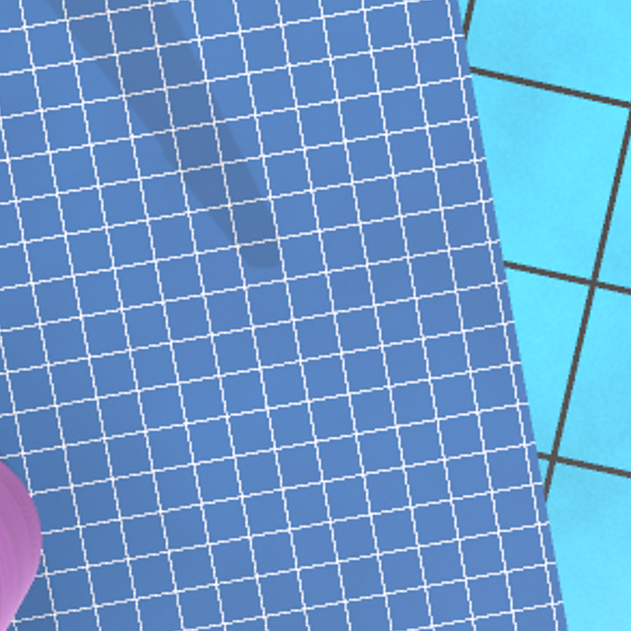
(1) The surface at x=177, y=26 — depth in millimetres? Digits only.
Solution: 228
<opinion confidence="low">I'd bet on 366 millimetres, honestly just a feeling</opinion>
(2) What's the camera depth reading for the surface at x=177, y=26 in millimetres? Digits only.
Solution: 228
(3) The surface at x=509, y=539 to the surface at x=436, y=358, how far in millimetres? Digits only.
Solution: 47
